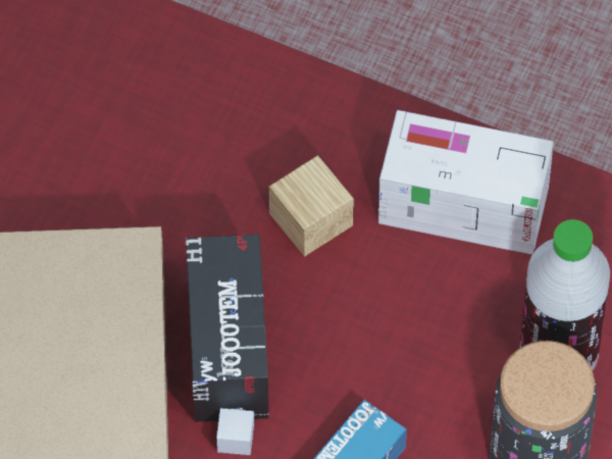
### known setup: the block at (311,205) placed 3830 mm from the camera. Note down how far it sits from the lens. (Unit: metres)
3.83 m

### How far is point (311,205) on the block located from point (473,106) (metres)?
1.37 m

